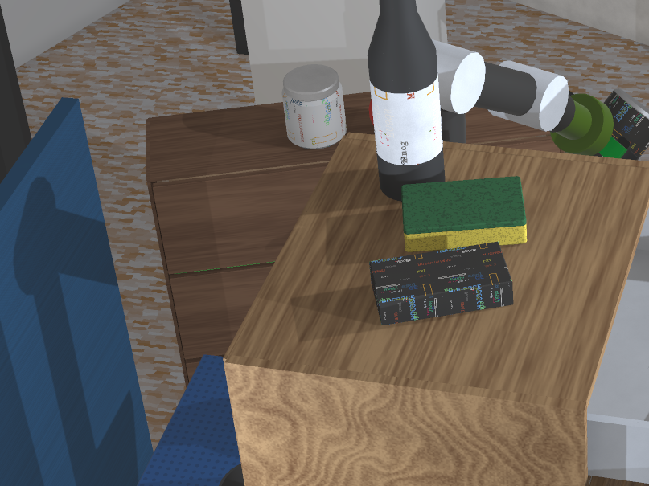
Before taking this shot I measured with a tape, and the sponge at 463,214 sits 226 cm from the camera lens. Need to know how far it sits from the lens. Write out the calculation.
Depth = 226.0 cm (as stated)
So the depth is 226.0 cm.
